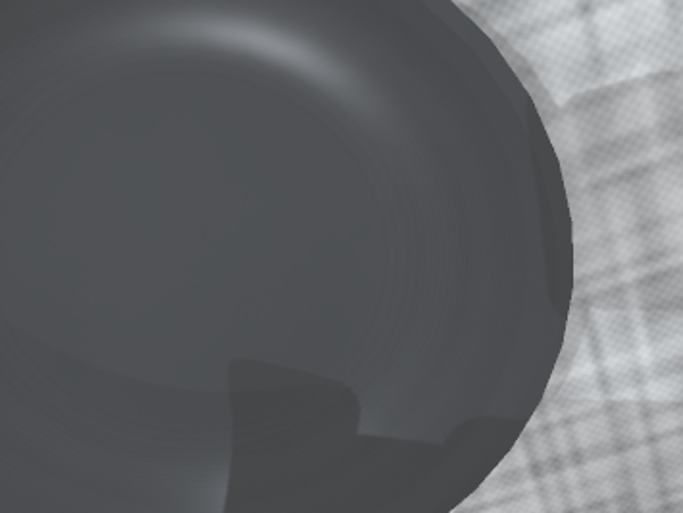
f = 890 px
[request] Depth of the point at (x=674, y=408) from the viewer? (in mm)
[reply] 209
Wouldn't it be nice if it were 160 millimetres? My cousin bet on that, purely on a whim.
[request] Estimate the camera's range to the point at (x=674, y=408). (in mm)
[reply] 209
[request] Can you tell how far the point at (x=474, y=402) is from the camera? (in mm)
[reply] 182
